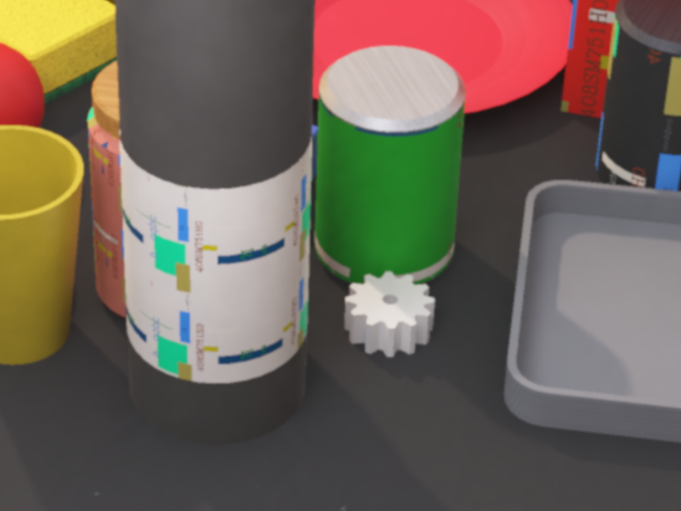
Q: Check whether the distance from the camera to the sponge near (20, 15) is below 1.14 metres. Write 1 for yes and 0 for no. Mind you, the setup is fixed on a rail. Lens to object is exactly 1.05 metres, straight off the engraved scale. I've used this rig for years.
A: 1
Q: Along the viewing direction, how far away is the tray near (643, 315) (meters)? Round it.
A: 0.94 metres
